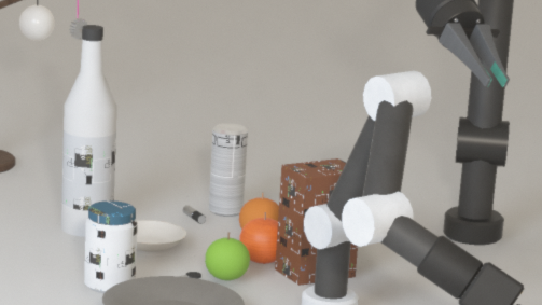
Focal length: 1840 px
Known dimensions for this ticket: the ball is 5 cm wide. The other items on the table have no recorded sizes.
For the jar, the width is 6 cm.
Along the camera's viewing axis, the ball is 269 cm out.
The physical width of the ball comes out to 5 cm.
